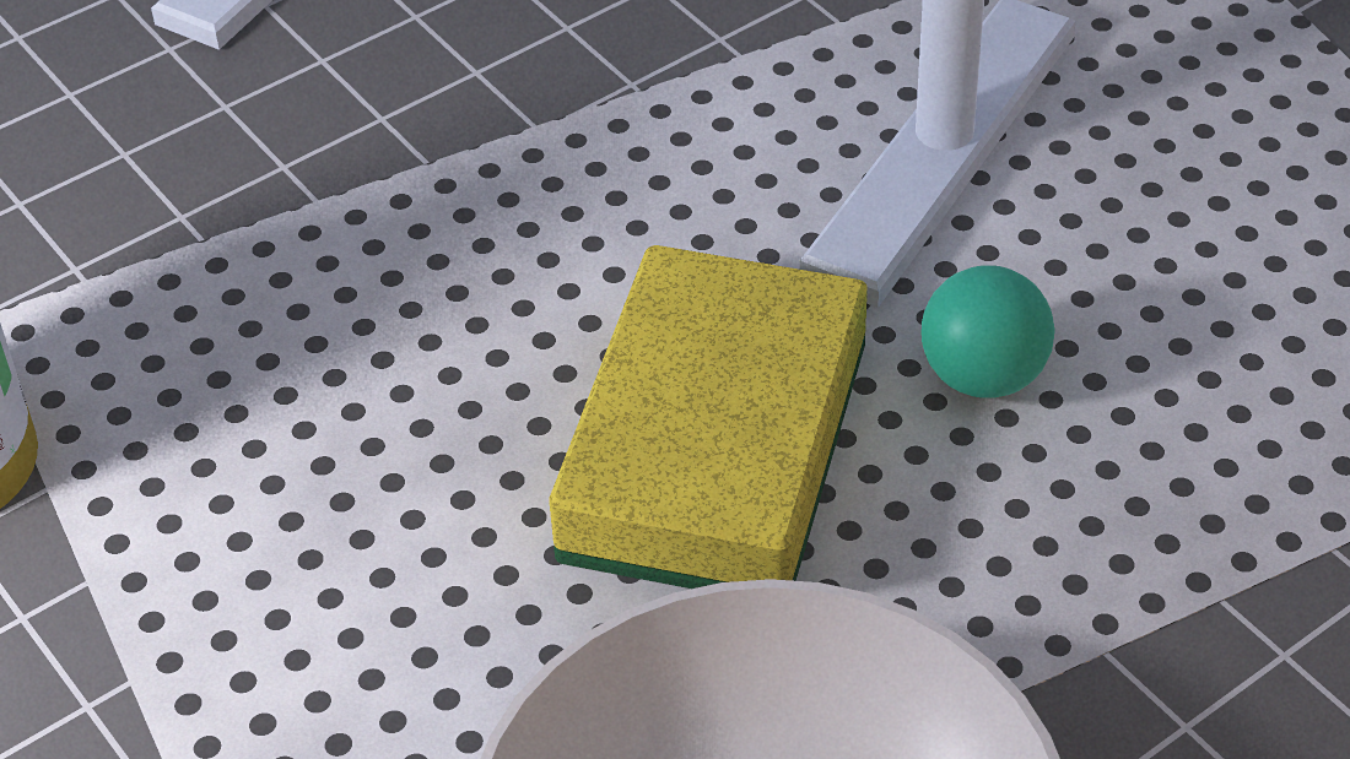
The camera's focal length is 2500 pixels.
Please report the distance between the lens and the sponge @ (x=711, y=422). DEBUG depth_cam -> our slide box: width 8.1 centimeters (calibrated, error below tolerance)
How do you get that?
Real span ~ 7.7 cm
Opposite edges: (593, 387), (831, 457)
Span in the image = sqrt((831 - 593)**2 + (457 - 387)**2) = 248 px
Depth = focal length * real span / span in the image = 2500 * 7.7 / 248 = 77.6 cm
